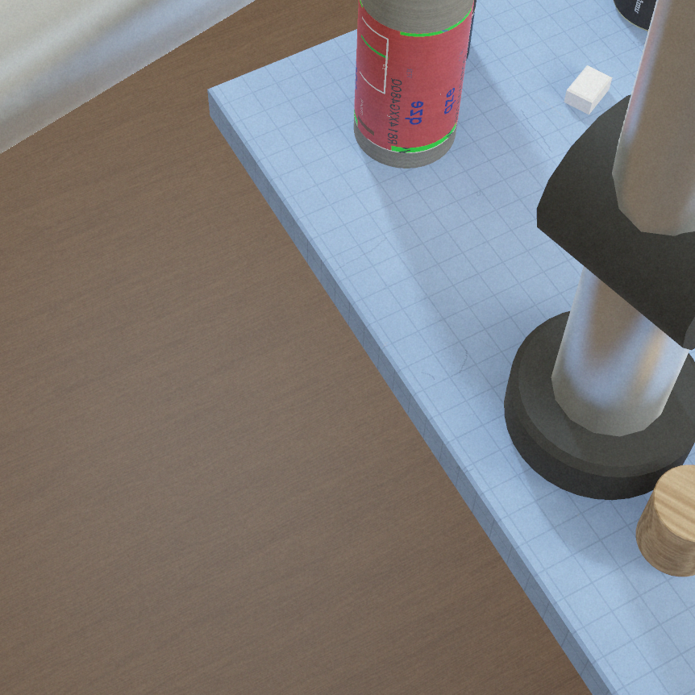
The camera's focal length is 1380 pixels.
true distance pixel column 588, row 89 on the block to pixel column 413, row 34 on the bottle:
16.6cm.
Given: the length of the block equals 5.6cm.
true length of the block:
5.6cm.
